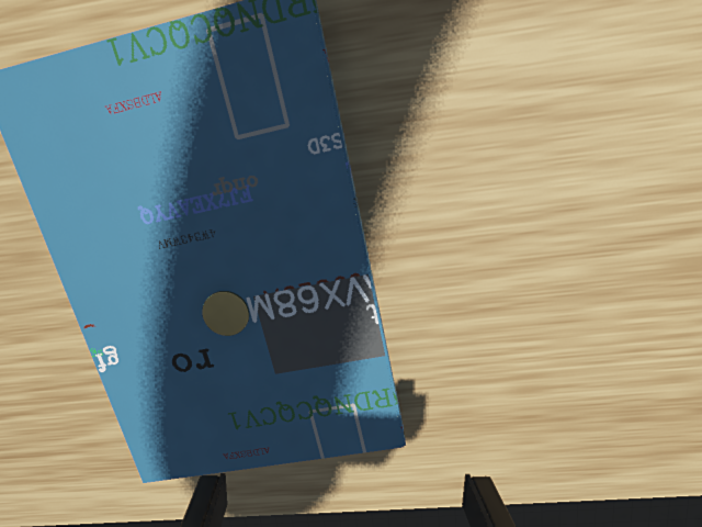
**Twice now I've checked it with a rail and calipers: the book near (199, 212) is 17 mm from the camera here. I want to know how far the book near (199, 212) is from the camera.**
I think there's been a mix-up: it looks like 16.8 cm, not 17 mm.

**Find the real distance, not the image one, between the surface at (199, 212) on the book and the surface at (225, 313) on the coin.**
4.4 cm

